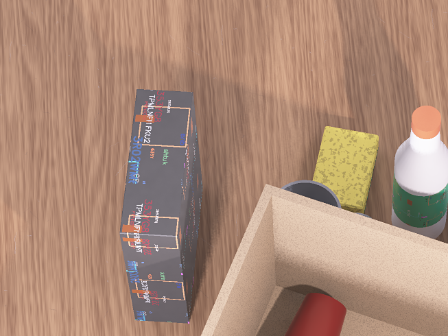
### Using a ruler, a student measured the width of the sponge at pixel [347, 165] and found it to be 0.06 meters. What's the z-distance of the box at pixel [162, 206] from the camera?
Approx. 2.21 meters.

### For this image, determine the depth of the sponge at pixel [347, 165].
Approx. 2.43 meters.

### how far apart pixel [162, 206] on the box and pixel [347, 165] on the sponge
Approx. 0.29 meters.

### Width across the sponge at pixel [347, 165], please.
0.06 meters.

